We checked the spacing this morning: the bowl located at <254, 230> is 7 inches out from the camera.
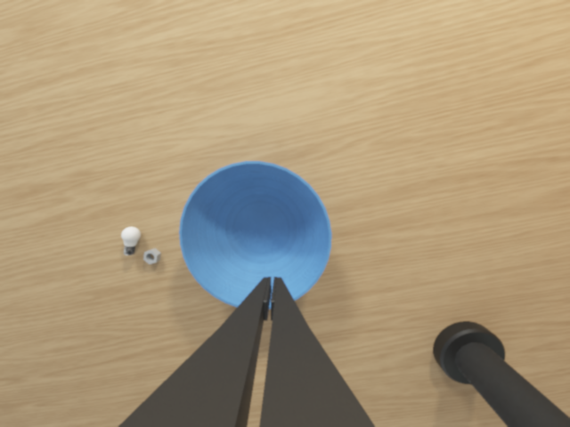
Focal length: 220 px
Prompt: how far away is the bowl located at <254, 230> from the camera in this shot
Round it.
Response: Depth: 7 inches.

